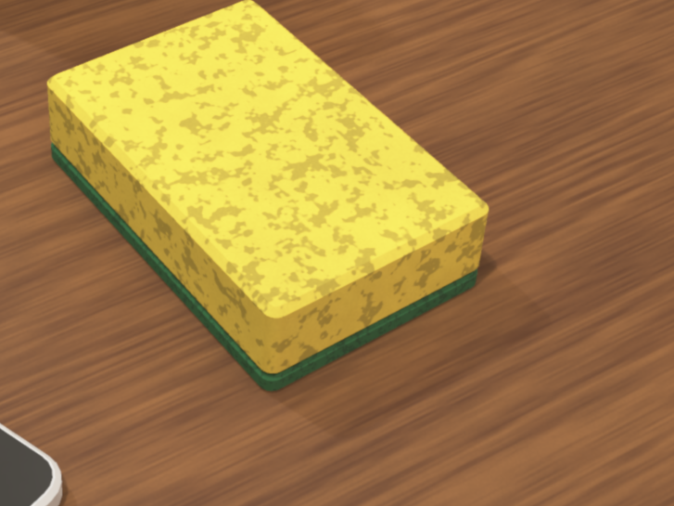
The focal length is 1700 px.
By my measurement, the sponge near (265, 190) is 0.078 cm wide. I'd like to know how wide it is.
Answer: Roughly 0.078m. The 0.078 cm figure must have the wrong number or unit.
